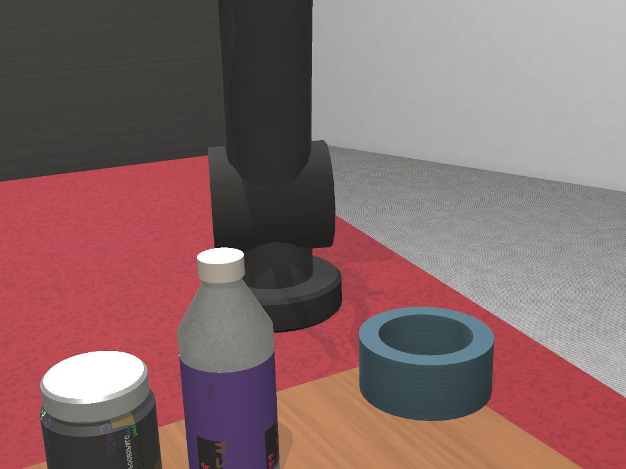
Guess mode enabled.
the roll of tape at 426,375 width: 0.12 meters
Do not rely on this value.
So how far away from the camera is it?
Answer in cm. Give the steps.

Physical size: about 10.4 cm
Edges: (359, 363), (492, 363)
Size in pixels = 492 - 359 = 133 px
Focal length: about 830 px
Distance = focal length * physical size / size in pixels = 830 * 10.4 / 133 = 64.9 cm
